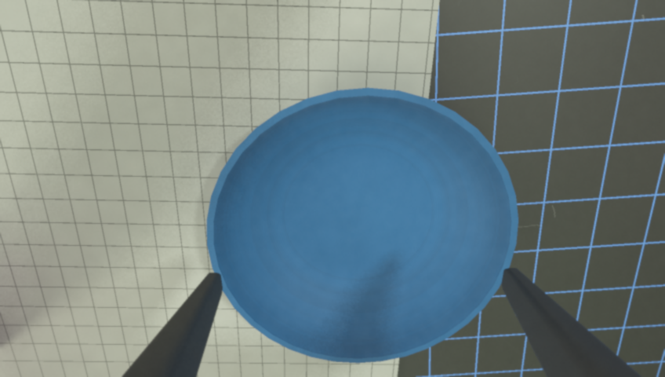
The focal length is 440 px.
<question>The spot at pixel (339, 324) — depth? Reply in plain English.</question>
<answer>Estimated at 23 cm.</answer>
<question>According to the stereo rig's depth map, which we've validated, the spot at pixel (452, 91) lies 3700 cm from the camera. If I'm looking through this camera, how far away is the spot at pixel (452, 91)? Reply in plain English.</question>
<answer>It looks closer to 20 cm, so I'd double-check that 3700 cm.</answer>
